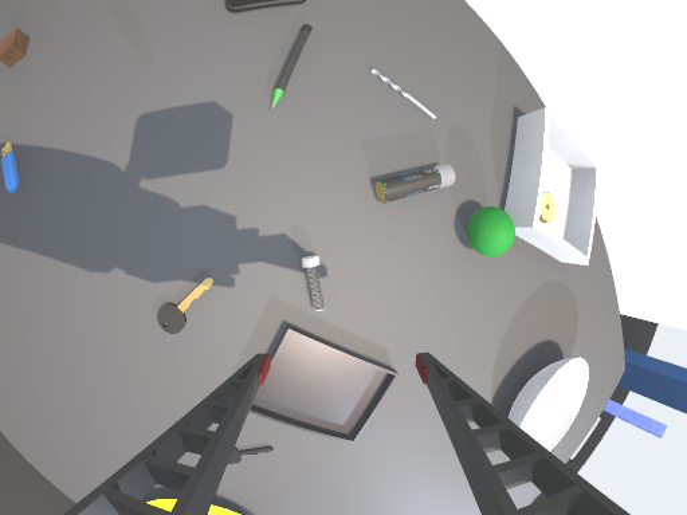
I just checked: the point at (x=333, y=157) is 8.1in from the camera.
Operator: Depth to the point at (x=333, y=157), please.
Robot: 8.1in
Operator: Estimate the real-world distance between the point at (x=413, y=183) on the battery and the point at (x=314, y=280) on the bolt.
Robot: approximately 4in
